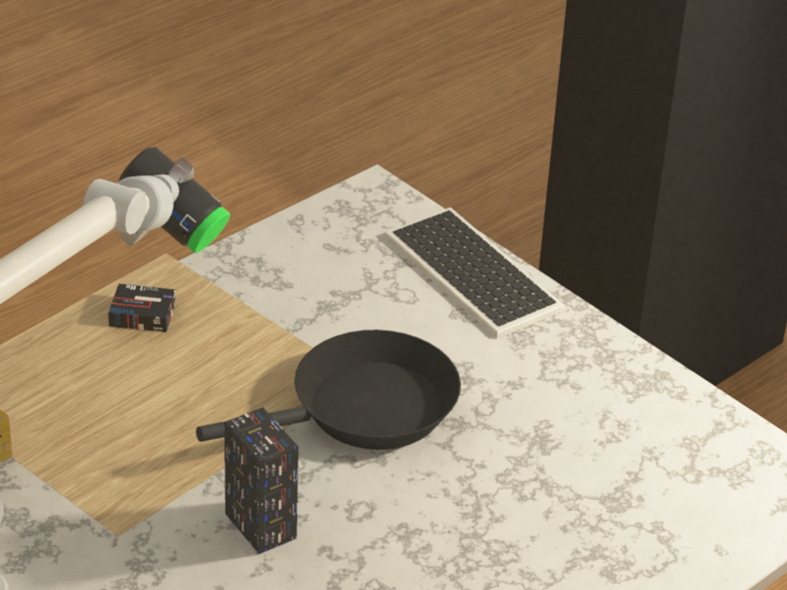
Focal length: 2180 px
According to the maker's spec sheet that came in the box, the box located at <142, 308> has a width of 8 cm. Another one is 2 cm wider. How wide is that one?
10 cm.

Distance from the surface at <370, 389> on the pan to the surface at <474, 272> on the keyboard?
28 cm.

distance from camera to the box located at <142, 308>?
283 cm.

